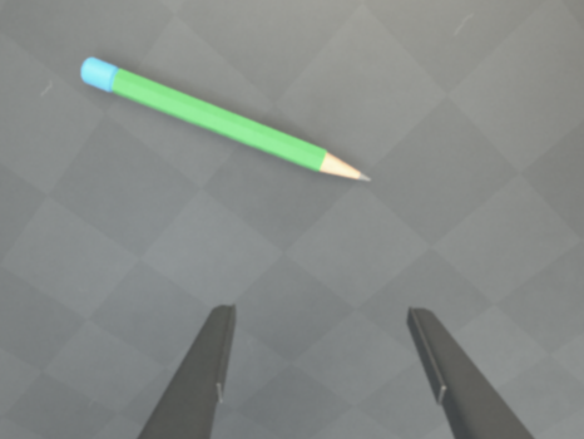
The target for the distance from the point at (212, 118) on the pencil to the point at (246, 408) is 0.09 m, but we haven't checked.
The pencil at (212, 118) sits 0.131 m from the camera.
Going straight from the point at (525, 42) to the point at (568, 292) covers 0.098 m.
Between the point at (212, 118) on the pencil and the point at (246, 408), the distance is 0.134 m.
